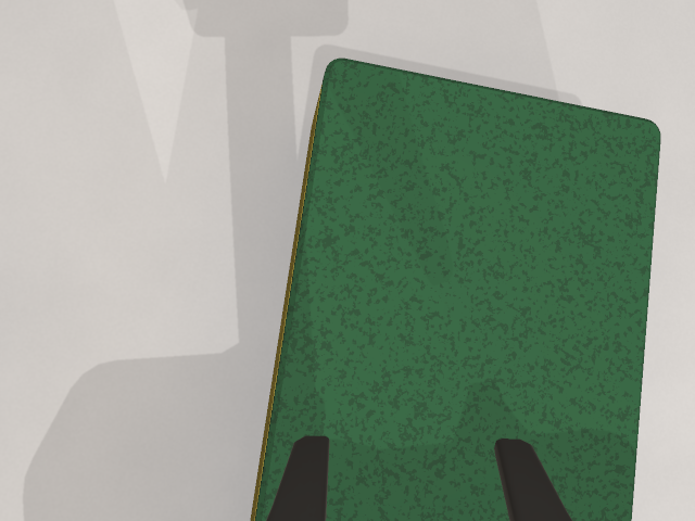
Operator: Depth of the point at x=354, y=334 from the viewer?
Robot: ~109 mm.
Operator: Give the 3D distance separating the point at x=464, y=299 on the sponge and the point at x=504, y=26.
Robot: ~85 mm.
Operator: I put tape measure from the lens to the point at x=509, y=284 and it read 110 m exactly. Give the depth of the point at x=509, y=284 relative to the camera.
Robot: Roughly 114 mm. The 110 m figure must have the wrong number or unit.
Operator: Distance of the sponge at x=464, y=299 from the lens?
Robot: ~113 mm.
